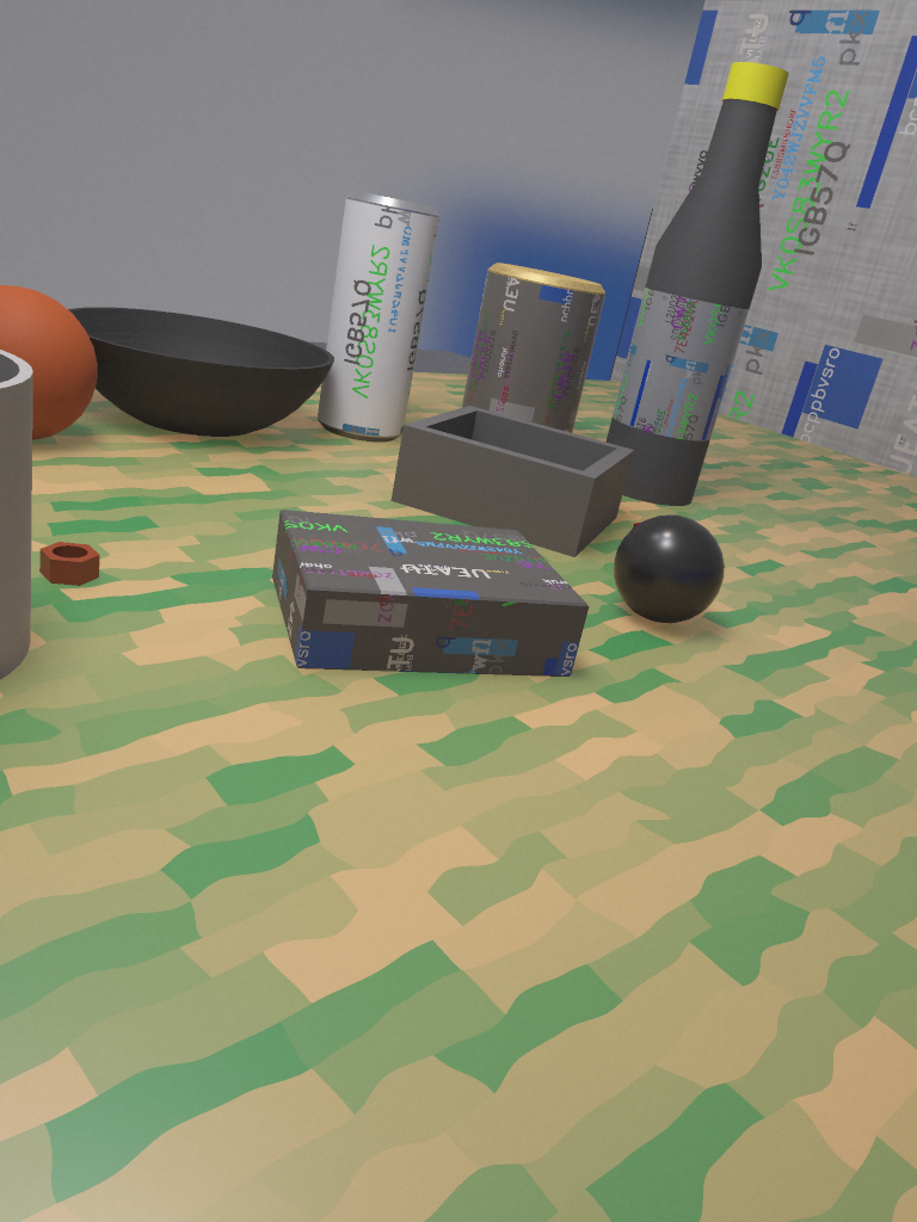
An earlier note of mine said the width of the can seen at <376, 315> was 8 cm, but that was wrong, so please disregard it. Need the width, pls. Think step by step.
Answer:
Distance ≈ 53.5 cm
Endpoints: (331, 311), (420, 326)
Size in the image = √((420 − 331)² + (326 − 311)²) = 90 px
Focal length ≈ 930 px
Real size = distance × size in the image / focal length = 53.5 × 90 / 930 = 5.2 cm
